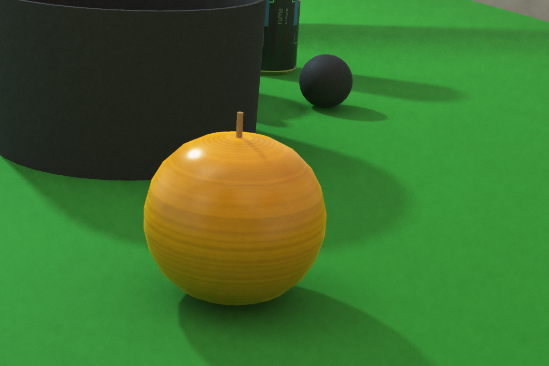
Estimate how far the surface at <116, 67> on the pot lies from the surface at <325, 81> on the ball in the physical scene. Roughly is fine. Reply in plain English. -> ~0.22 m
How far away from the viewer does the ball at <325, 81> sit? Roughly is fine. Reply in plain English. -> It's about 0.7 m away.
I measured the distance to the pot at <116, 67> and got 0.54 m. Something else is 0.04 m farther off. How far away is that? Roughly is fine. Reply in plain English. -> That would be 0.58 m.
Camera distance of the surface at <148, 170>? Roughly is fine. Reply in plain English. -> That's 0.56 m.
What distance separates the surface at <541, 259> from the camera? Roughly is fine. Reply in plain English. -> Depth: 0.49 m.
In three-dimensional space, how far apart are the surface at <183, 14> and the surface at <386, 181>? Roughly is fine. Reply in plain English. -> 0.16 m
